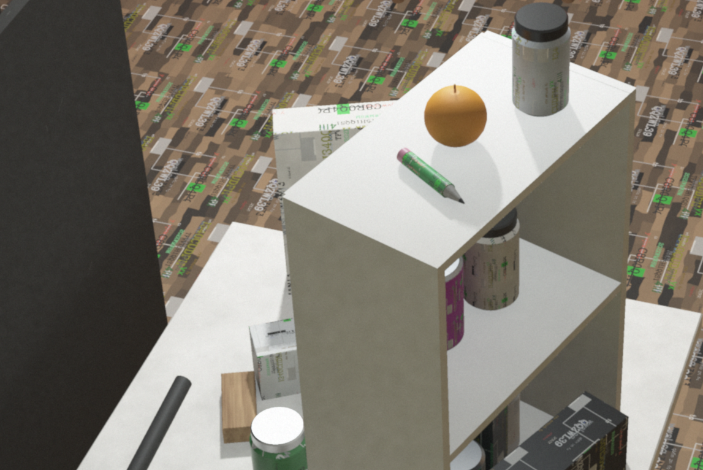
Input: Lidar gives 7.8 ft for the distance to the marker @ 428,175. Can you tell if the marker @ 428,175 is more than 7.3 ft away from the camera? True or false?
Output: True
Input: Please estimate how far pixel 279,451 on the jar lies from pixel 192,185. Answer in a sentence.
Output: It comes to 6.8 ft.
